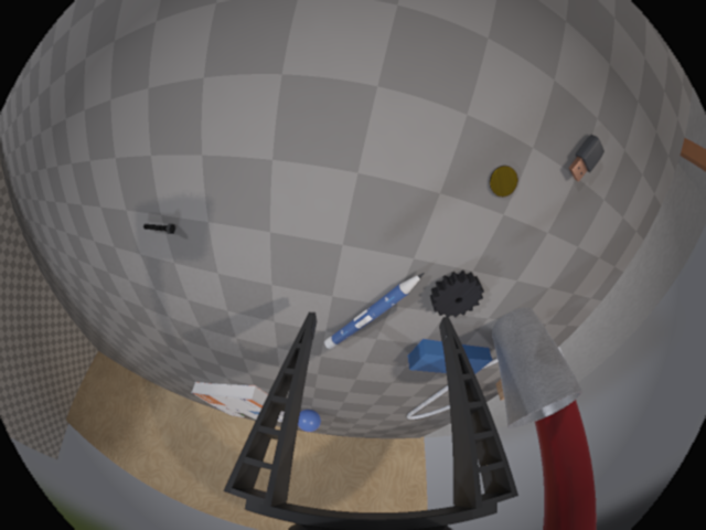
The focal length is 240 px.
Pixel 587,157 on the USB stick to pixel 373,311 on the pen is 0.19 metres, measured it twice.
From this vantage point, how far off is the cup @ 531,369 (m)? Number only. 0.136
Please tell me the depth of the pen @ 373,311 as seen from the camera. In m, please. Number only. 0.177
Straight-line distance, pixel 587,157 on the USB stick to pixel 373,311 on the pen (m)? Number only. 0.19
